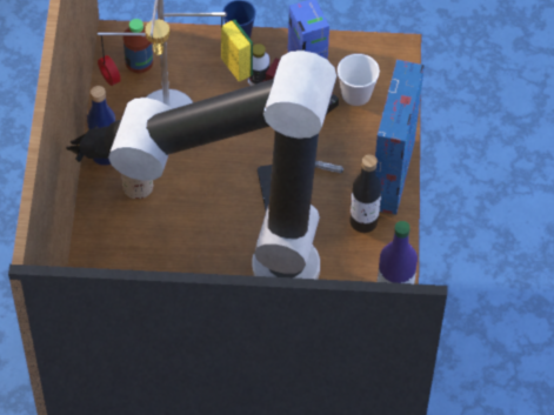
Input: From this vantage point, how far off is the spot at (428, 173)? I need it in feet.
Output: 17.3
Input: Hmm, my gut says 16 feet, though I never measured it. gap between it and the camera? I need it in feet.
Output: 17.3
